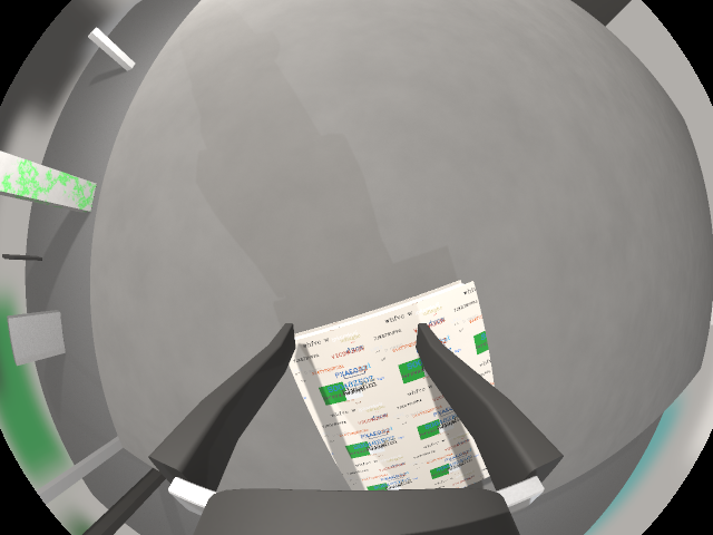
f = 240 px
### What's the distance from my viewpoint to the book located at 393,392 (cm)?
13.8

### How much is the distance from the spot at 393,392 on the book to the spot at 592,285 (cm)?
21.7

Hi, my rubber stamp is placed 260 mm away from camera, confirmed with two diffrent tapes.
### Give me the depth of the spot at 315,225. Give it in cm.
16.1

